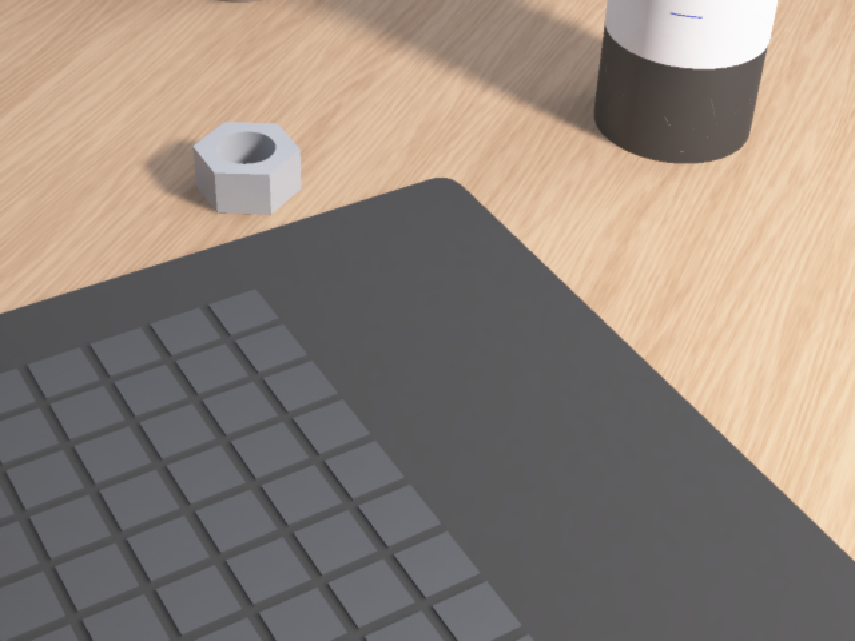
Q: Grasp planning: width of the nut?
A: 0.036 meters
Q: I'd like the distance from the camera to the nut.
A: 0.494 meters
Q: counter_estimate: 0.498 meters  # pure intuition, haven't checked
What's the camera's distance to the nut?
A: 0.494 meters
